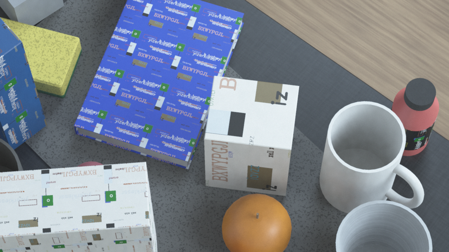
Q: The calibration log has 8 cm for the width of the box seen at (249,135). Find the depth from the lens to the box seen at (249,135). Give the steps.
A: Physical size ~ 8.0 cm (as stated)
Opposite edges: (205, 130), (292, 141)
Size in pixels = sqrt((292 - 205)**2 + (141 - 130)**2) = 88 px
Focal length ~ 1310 px
Depth = focal length * physical size / size in pixels = 1310 * 8.0 / 88 = 119.1 cm
